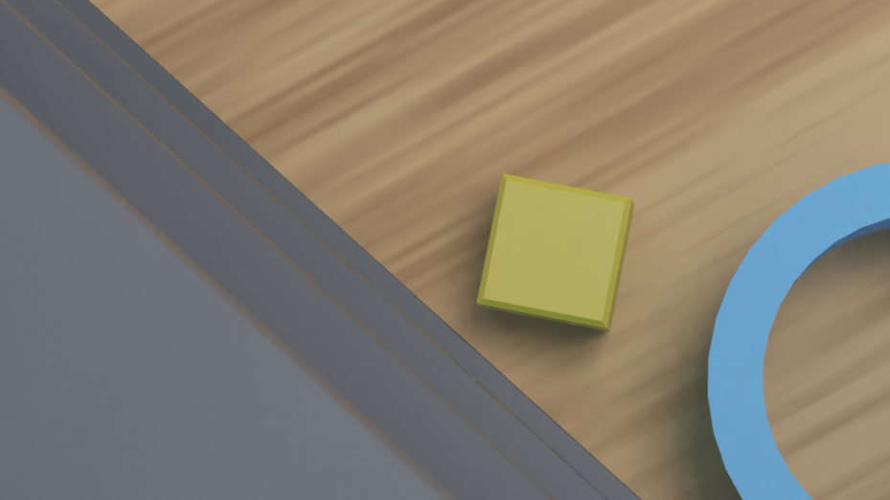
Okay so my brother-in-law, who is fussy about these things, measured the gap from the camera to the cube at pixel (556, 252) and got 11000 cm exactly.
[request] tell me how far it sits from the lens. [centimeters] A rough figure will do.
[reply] 11000 cm can't be right. It looks like about 76 cm.
